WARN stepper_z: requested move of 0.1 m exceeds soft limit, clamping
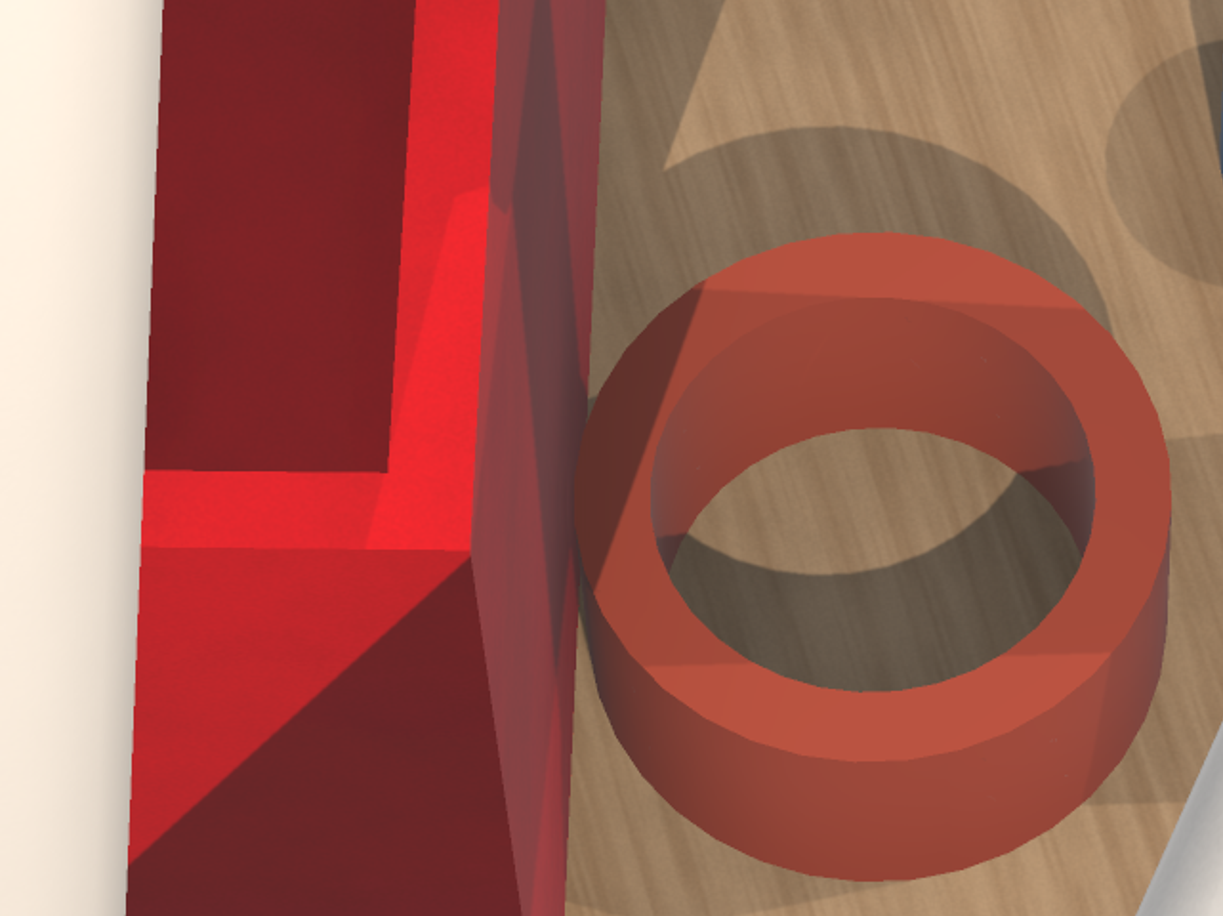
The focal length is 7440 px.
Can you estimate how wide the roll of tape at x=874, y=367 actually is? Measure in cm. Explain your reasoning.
Depth ≈ 126.2 cm
Edge pixels: (579, 557), (1168, 557)
Size in the image = 1168 − 579 = 589 px
Physical size = depth × size in the image / focal length = 126.2 × 589 / 7440 = 10.0 cm
